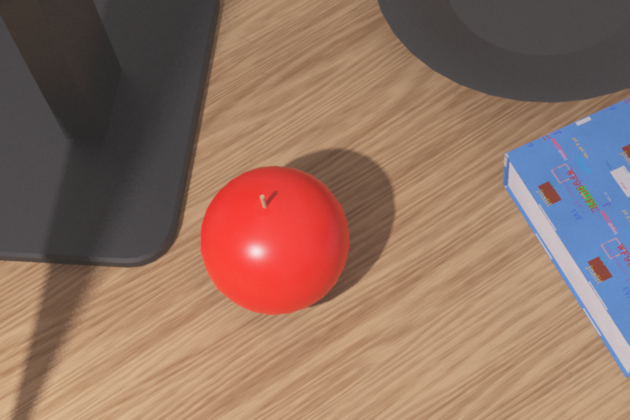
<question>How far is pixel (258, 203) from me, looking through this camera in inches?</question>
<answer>approx. 24.8 in</answer>
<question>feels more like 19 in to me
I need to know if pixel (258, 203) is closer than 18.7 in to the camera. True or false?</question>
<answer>false</answer>
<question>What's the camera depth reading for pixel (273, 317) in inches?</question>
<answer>approx. 26.8 in</answer>
